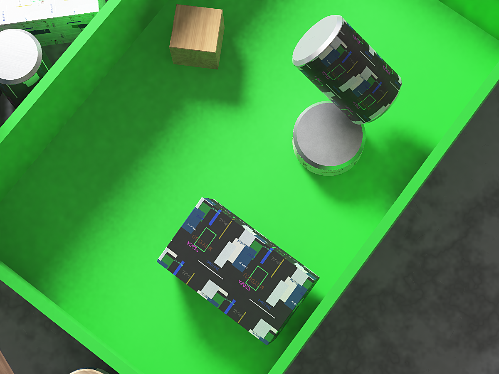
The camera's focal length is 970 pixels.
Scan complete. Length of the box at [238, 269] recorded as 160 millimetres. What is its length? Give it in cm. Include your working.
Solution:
Actual size = 16.0 cm (given)
There's nothing to calculate: the length is 16.0 cm.
